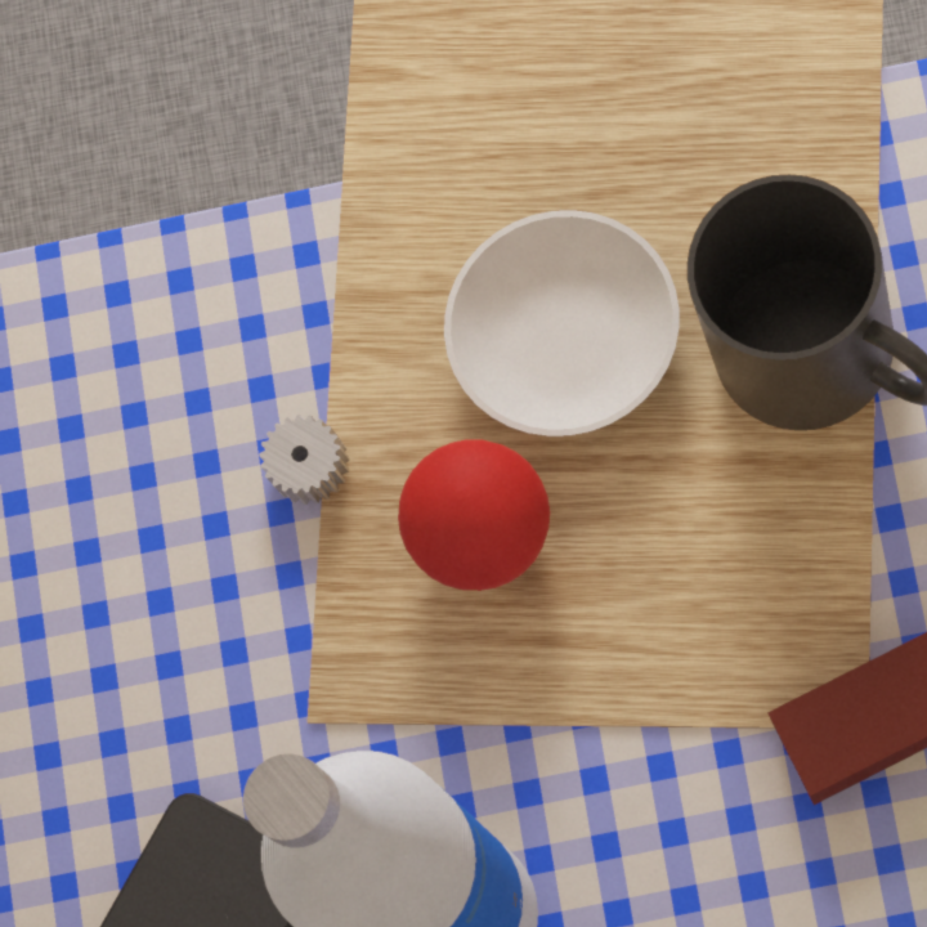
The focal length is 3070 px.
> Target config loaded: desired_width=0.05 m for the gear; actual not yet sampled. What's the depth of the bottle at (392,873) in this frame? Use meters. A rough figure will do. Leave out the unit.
1.13
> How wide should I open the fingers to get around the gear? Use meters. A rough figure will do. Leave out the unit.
0.04
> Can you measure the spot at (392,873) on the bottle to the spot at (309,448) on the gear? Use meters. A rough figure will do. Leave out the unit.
0.31
